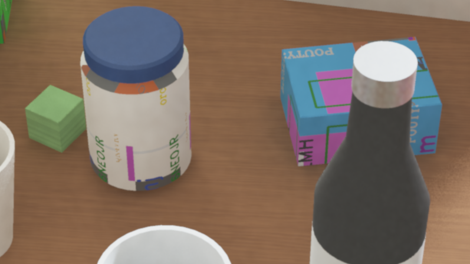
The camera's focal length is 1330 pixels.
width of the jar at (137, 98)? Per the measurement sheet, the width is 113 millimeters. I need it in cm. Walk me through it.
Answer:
Actual span = 11.3 cm, as given
So the width is 11.3 cm.
